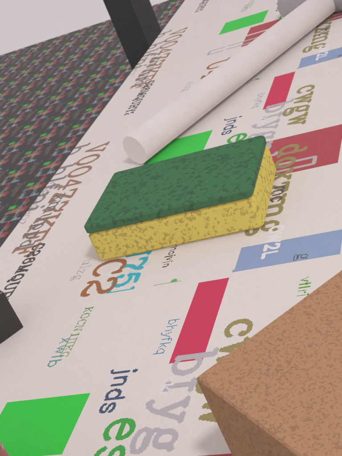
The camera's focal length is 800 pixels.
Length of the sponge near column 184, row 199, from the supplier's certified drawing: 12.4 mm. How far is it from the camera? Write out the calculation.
12.4 mm can't be right, so I'll go by the picture.
Real span ≈ 12.4 cm
Edge pixels: (84, 226), (274, 177)
Span in pixels = √((274 - 84)² + (226 - 177)²) = 196 px
Depth = focal length × real span / span in pixels = 800 × 12.4 / 196 = 50.6 cm
